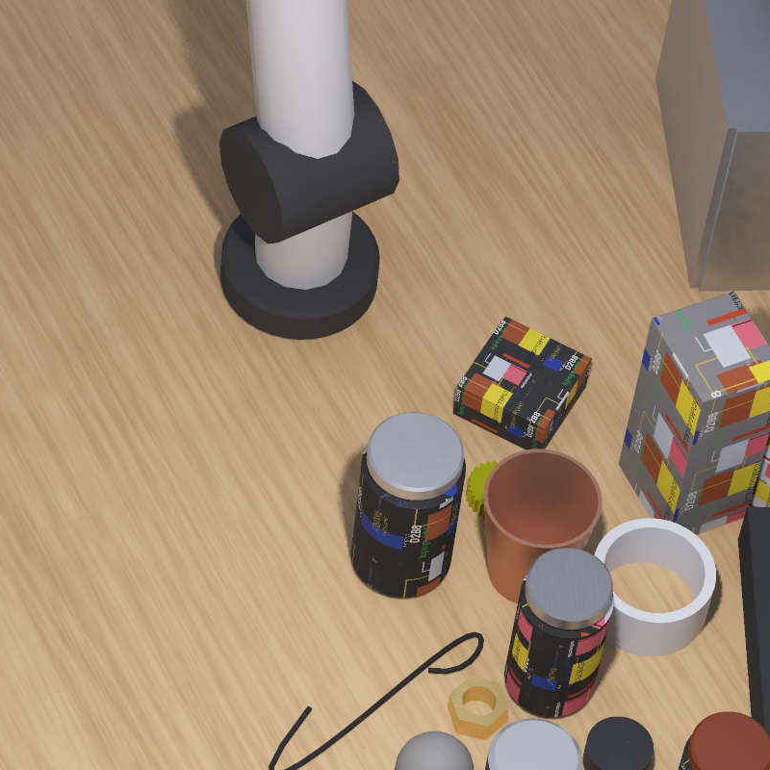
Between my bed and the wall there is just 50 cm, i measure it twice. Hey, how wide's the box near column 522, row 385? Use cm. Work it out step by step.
Depth ≈ 268.5 cm
Endpoints: (474, 362), (570, 410)
Size in the image = √((570 - 474)² + (410 - 362)²) = 107 px
Focal length ≈ 3470 px
Real size = depth × size in the image / focal length = 268.5 × 107 / 3470 = 8.3 cm
